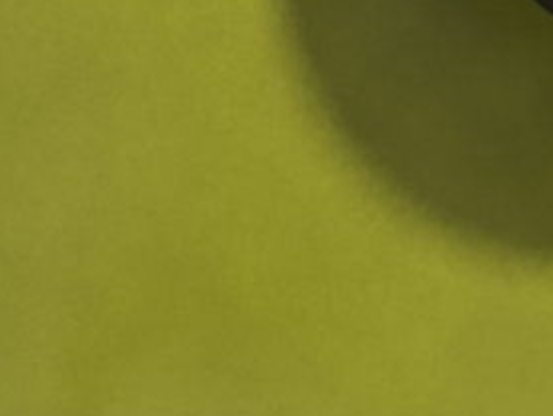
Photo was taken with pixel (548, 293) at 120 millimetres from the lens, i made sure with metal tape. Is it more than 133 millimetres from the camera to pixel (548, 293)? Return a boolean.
False
